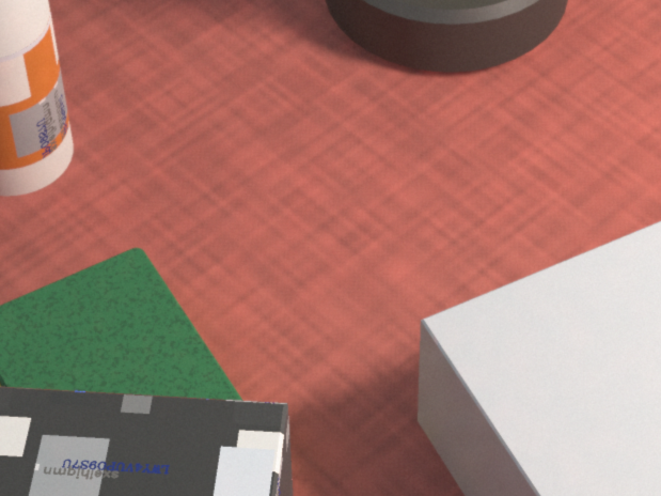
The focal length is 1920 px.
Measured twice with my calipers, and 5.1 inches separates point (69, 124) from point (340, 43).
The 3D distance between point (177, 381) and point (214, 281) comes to 3.1 inches.
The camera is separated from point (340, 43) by 34.9 inches.
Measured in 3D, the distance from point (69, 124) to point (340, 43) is 5.1 inches.
